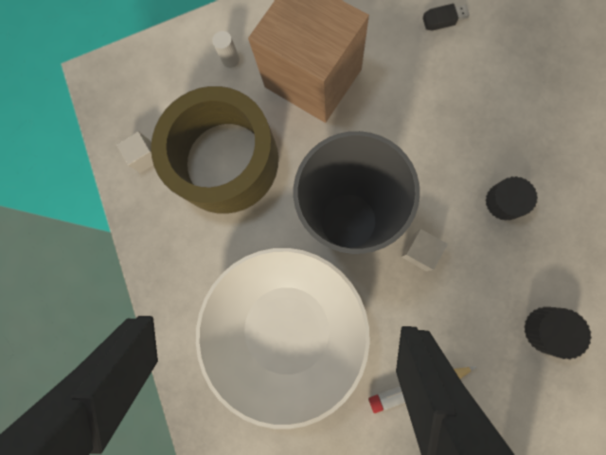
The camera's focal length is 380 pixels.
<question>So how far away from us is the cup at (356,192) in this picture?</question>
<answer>33.7cm.</answer>
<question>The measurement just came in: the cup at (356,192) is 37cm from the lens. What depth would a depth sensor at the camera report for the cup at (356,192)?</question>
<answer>37cm.</answer>
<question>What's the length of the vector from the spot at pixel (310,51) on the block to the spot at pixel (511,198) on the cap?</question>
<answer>22.5cm.</answer>
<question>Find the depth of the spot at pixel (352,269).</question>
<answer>37.3cm.</answer>
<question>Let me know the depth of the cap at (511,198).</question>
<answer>34.9cm.</answer>
